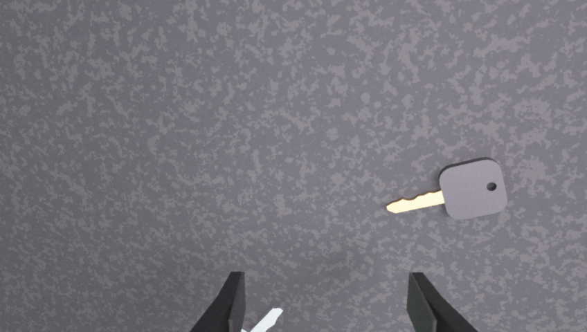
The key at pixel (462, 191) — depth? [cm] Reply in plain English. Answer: Depth: 18.5 centimetres.
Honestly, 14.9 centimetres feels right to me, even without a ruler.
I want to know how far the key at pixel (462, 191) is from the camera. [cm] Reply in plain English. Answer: 18.5 centimetres or so.
